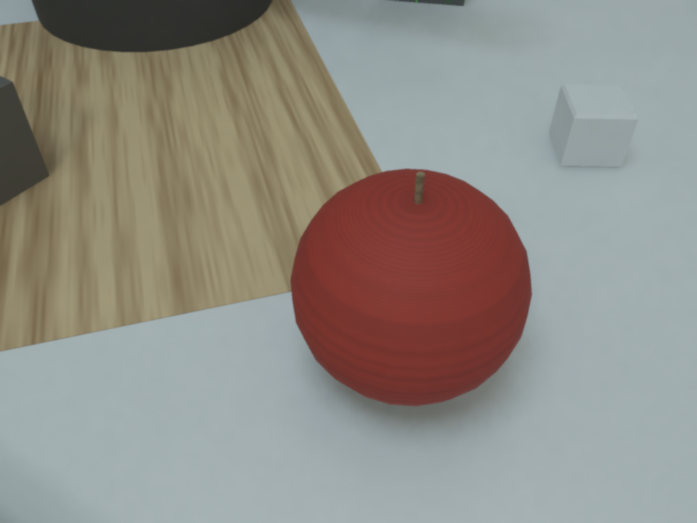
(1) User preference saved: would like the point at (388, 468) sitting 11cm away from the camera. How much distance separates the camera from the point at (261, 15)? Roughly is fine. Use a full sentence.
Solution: Along the camera's viewing axis, the point at (261, 15) is 45cm out.
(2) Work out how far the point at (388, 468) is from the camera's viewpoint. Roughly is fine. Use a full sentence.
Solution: The scene depth at the point at (388, 468) is 22cm.
